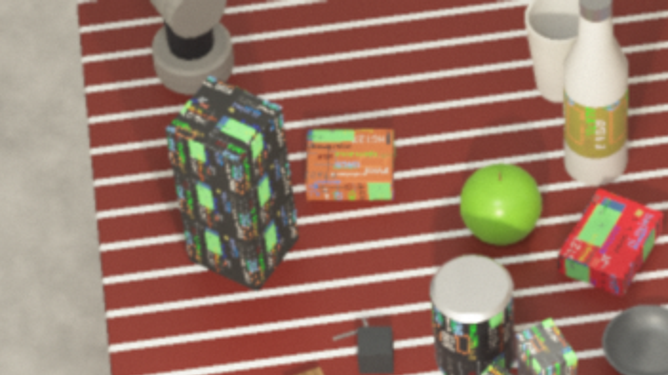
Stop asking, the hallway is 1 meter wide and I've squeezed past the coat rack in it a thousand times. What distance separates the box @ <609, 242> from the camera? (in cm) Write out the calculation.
Physical span ≈ 7.2 cm
Opposite edges: (578, 223), (642, 261)
Span in pixels = sqrt((642 - 578)^2 + (261 - 223)^2) = 74 px
Focal length ≈ 2970 px
Distance from the camera = focal length * physical span / span in pixels = 2970 * 7.2 / 74 = 289.0 cm
